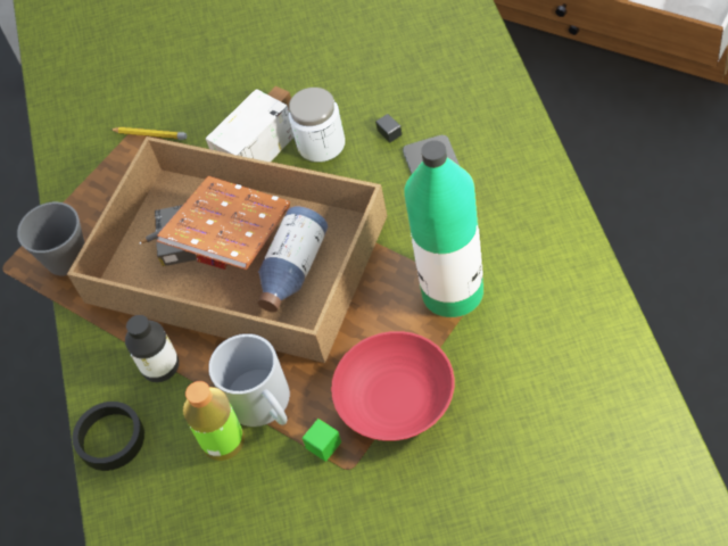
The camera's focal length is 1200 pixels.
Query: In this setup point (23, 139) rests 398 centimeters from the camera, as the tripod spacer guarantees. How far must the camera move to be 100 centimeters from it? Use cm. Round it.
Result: 298 centimeters.
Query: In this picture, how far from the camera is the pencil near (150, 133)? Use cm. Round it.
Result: ~242 centimeters.
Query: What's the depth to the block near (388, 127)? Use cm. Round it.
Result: ~232 centimeters.
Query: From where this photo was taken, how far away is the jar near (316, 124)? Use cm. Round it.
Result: ~224 centimeters.
